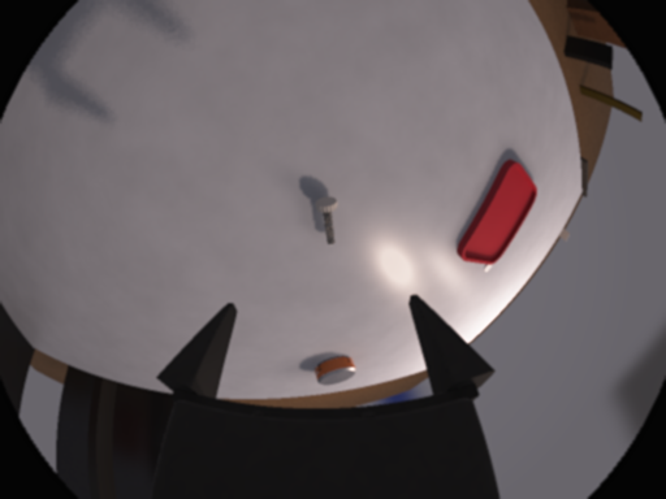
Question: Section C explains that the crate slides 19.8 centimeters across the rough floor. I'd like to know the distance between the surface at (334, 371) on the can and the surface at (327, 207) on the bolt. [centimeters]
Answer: About 33.4 centimeters.

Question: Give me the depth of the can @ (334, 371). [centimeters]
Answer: About 38.1 centimeters.

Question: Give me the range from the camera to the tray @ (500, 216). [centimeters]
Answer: About 29.8 centimeters.

